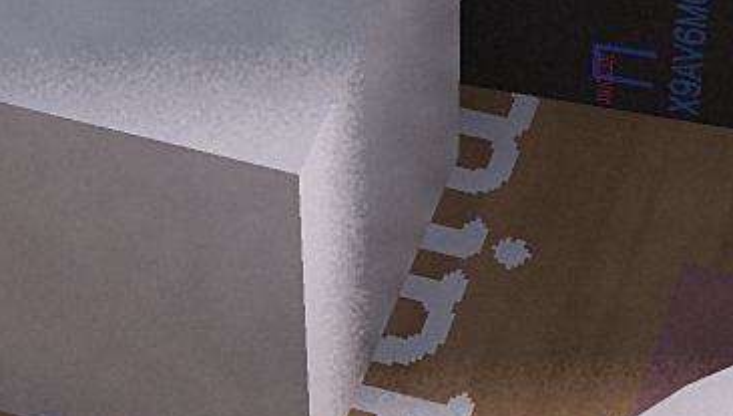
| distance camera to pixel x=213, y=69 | 11.4 inches. |
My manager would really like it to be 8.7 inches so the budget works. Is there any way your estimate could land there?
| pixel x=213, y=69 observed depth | 11.4 inches. |
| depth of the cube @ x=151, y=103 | 11.3 inches. |
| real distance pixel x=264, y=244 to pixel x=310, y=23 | 0.9 inches. |
